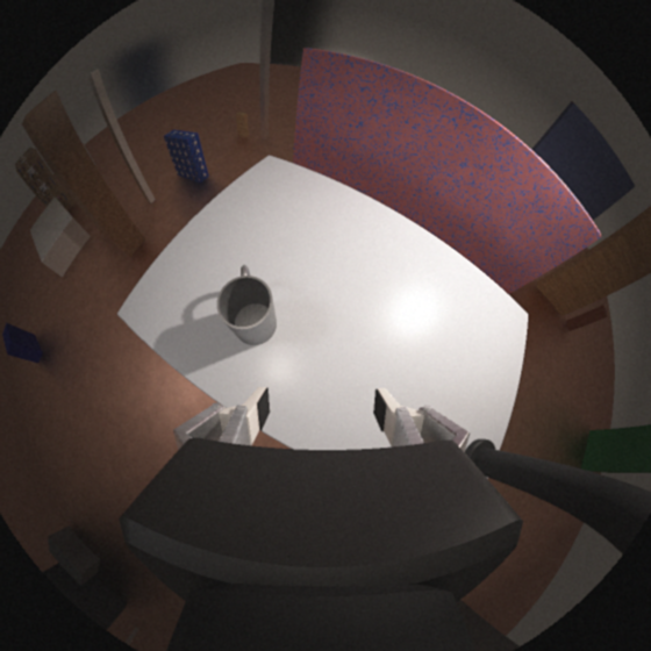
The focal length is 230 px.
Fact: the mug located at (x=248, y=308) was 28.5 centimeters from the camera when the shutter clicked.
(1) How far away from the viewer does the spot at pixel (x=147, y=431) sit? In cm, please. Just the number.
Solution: 61.9
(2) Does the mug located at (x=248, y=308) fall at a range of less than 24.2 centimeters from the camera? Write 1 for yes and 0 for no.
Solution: 0
